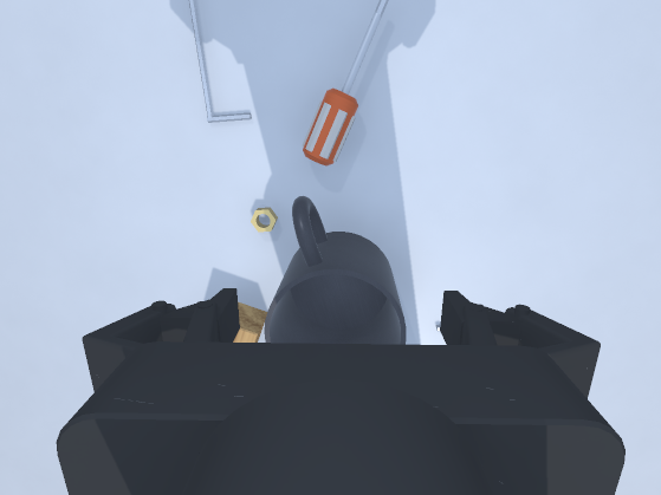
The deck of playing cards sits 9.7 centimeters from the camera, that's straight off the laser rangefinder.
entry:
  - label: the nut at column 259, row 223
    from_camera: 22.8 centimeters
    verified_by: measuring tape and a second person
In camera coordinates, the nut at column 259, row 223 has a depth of 22.8 centimeters.
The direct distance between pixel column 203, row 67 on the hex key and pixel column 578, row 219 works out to 22 centimeters.
